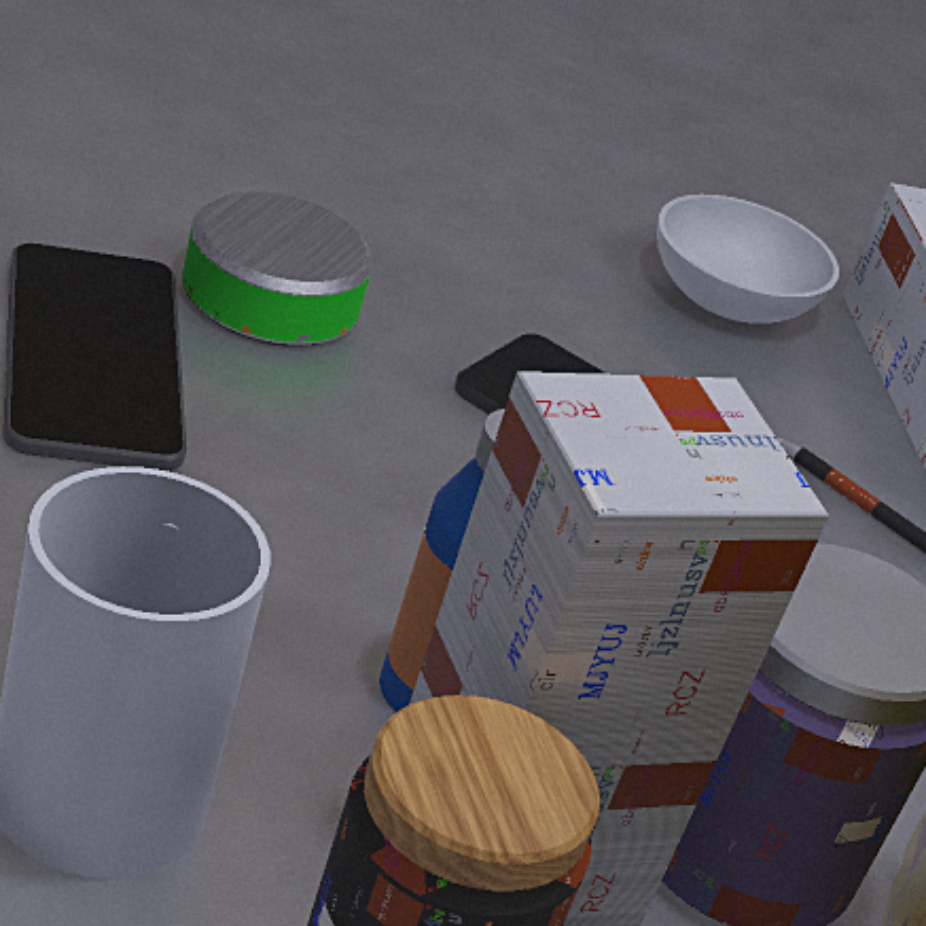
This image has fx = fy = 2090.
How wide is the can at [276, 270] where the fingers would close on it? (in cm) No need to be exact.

It's about 8 centimeters across.

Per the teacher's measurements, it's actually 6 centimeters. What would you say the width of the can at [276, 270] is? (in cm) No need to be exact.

6 centimeters wide.

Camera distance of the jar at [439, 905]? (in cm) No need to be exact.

42 centimeters from the camera.

